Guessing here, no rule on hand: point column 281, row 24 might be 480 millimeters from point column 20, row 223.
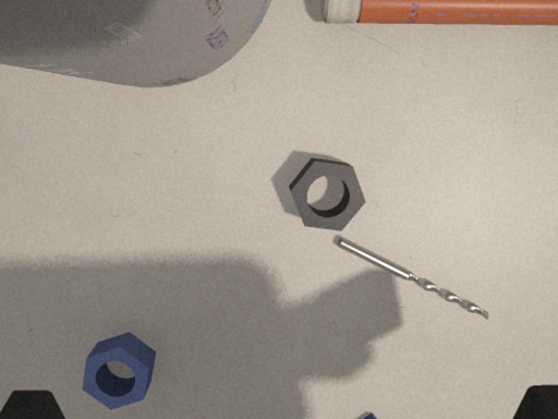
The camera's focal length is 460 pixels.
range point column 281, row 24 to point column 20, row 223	100 millimeters.
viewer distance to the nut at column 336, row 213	136 millimeters.
